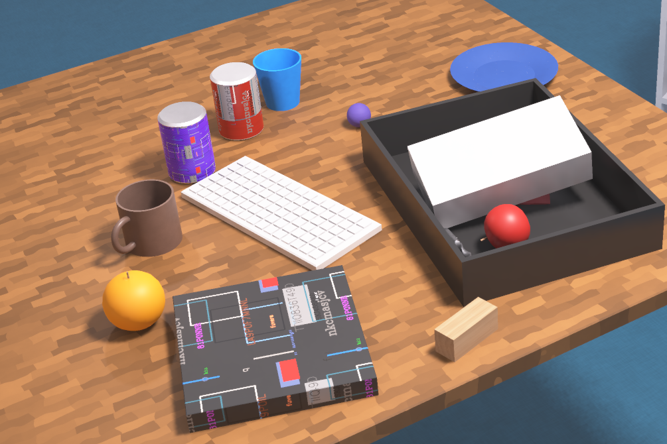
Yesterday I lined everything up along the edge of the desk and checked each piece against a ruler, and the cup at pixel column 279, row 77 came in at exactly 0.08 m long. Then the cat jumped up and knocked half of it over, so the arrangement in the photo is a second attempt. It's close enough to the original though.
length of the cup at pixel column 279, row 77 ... 0.08 m
